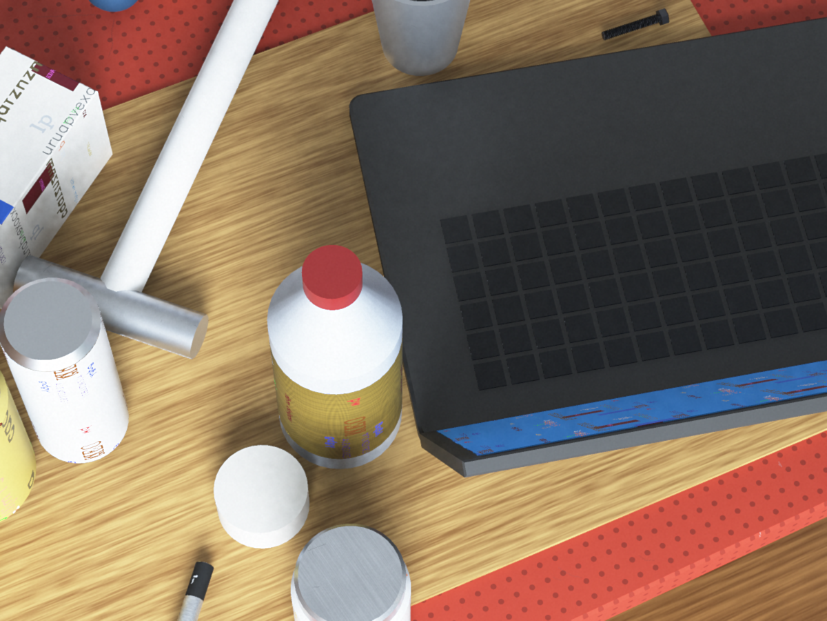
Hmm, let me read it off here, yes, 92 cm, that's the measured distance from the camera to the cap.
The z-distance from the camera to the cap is 92 cm.
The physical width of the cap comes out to 4 cm.
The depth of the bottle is 85.4 cm.
